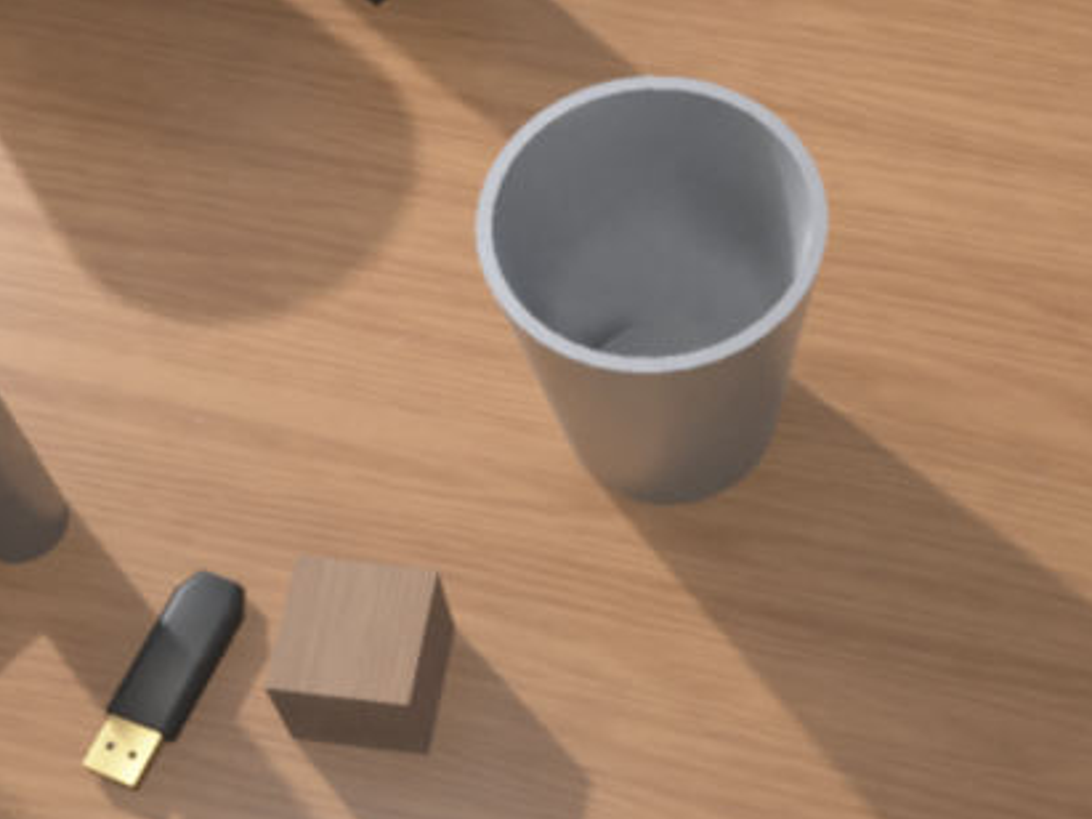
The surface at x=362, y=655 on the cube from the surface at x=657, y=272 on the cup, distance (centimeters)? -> 11
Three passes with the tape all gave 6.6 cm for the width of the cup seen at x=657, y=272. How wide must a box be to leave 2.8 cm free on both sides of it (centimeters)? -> 12.2
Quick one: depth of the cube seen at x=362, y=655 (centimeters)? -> 45.5
